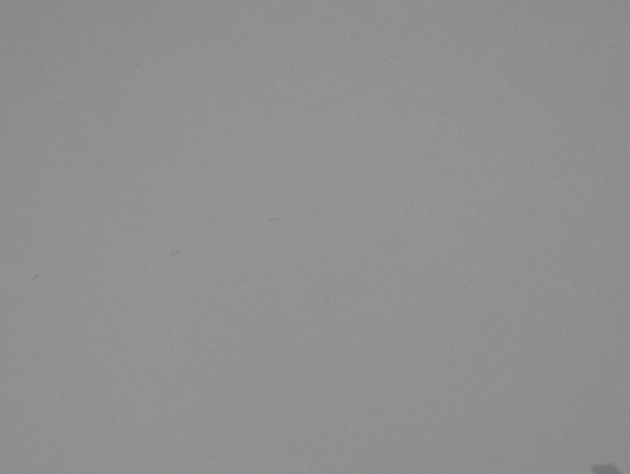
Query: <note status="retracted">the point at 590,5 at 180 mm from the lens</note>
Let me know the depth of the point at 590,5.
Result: 240 mm
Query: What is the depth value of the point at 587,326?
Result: 166 mm
